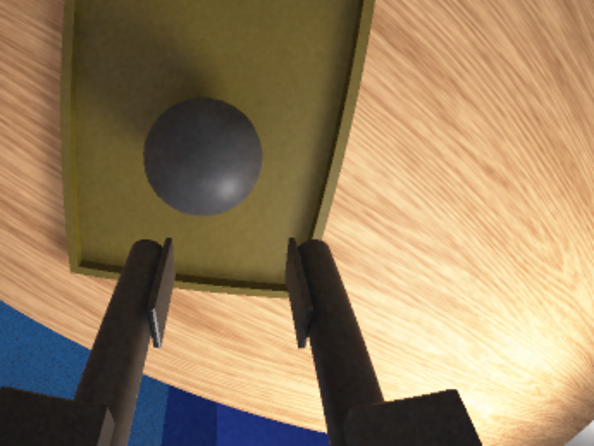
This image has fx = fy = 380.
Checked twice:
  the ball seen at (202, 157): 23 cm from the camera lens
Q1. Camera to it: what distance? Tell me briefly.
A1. It's 23 cm, as stated.

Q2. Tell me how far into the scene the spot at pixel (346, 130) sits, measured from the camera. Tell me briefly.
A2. Depth: 31.8 cm.

